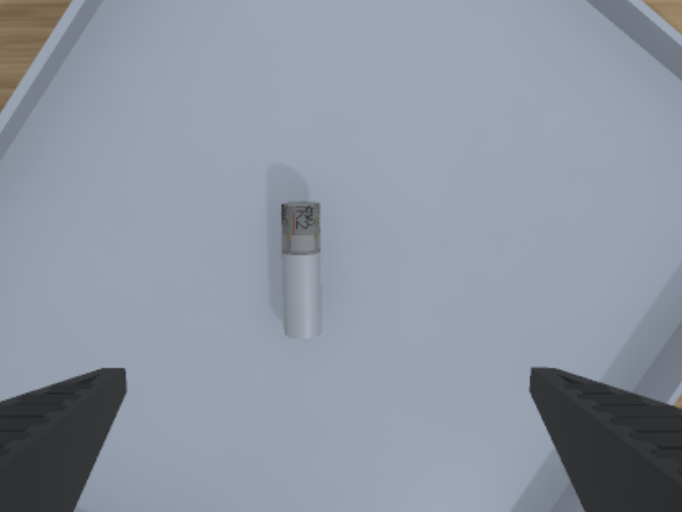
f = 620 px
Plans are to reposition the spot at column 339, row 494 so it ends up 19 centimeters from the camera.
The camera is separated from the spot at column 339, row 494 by 26.2 centimeters.
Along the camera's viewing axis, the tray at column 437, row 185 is 24.5 centimeters out.
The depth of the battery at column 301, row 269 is 22.5 centimeters.
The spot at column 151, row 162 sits 22.1 centimeters from the camera.
